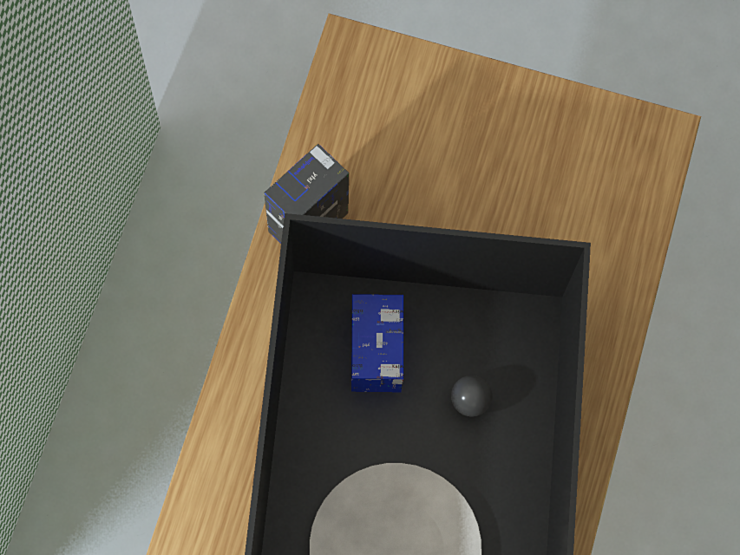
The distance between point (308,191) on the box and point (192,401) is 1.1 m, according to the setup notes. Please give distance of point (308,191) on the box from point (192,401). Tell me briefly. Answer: 1.1 m
